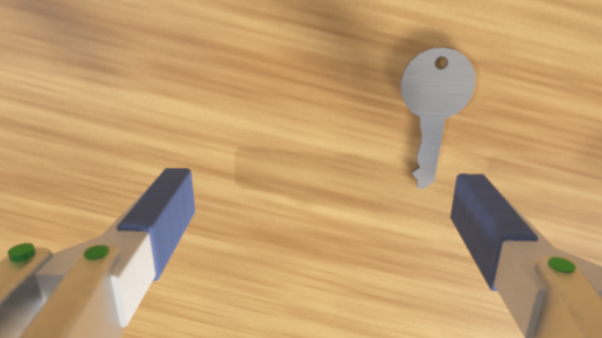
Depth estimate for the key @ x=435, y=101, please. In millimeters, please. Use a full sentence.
The key @ x=435, y=101 is at a depth of 134 millimeters.
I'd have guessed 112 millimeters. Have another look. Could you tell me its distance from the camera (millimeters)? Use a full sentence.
Seen from the camera, the key @ x=435, y=101 lies at a depth of 134 millimeters.
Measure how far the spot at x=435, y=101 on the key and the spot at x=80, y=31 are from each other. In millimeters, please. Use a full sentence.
As the crow flies, the spot at x=435, y=101 on the key to the spot at x=80, y=31 is 115 millimeters.
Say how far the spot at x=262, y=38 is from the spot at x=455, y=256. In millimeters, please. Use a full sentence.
The segment joining the spot at x=262, y=38 and the spot at x=455, y=256 has a length of 101 millimeters.
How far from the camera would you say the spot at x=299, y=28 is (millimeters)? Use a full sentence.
The distance from the camera to the spot at x=299, y=28 is 132 millimeters.
